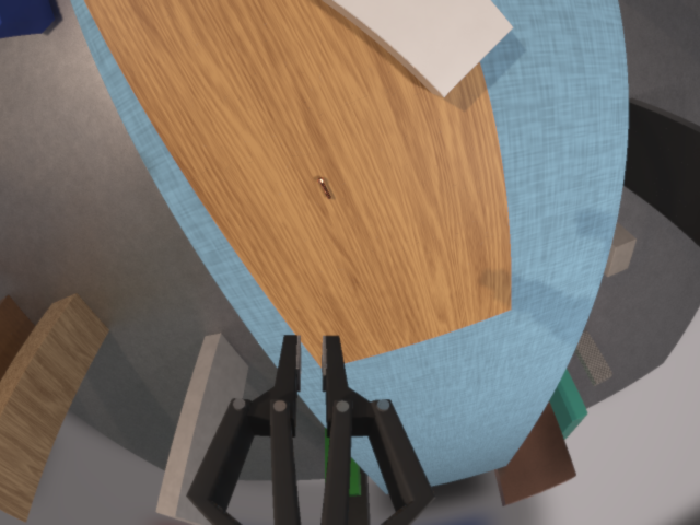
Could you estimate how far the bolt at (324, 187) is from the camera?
I'd say 27.9 cm.
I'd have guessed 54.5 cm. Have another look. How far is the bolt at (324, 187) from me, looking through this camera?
About 27.9 cm from the camera.
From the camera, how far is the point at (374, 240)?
It's roughly 32.2 cm from the lens.
